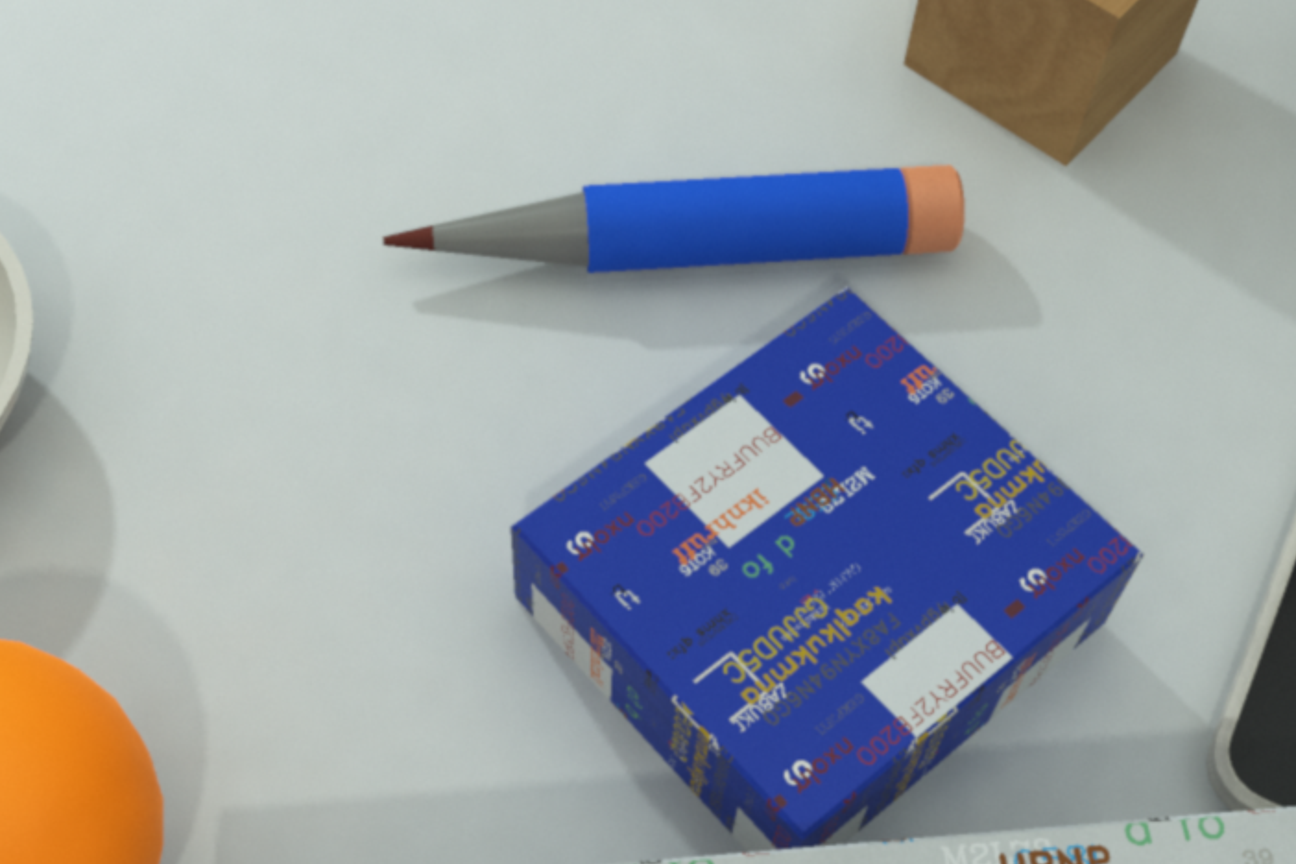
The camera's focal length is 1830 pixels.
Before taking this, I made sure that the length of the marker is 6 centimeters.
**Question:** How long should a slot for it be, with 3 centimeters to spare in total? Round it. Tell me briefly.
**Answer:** That comes to 9 centimeters.

